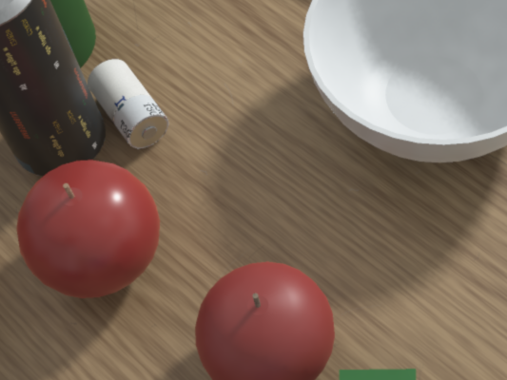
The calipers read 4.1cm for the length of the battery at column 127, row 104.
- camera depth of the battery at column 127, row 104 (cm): 39.6
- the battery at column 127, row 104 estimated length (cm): 4.1
